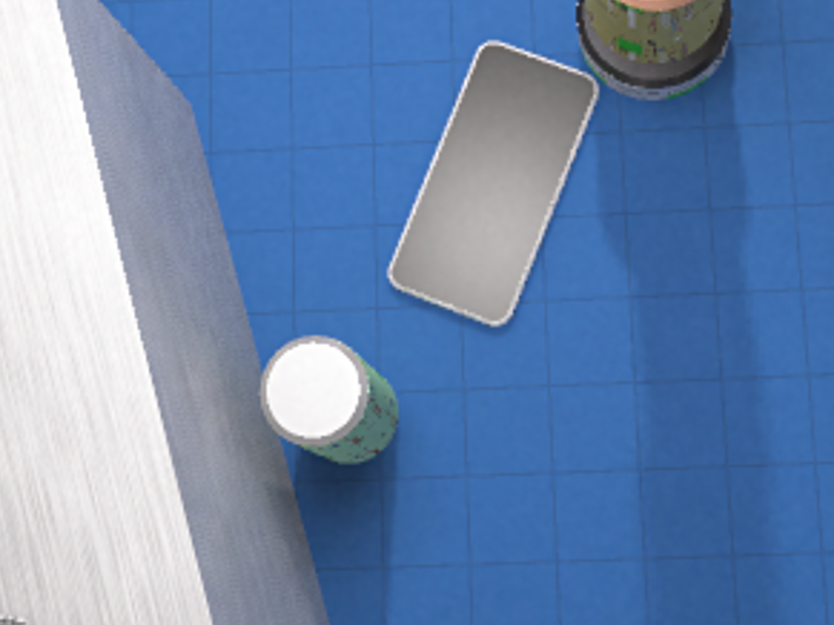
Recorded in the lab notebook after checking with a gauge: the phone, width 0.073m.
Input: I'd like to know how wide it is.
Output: 0.073m
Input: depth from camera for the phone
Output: 1.097m
